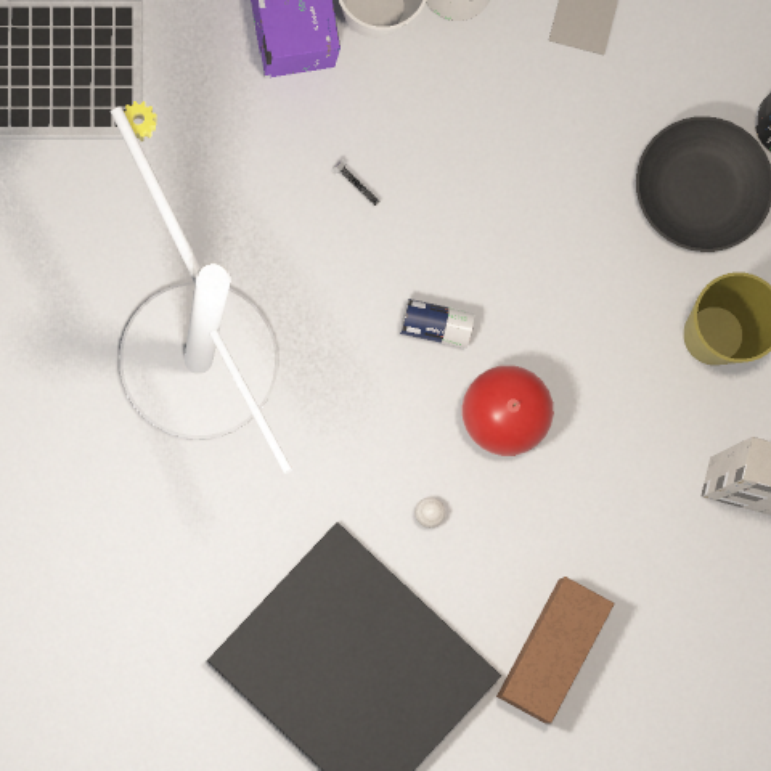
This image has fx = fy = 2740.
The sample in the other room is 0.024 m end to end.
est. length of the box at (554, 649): 0.12 m
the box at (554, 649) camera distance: 2.41 m
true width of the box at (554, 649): 0.05 m
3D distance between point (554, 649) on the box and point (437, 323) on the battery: 0.31 m
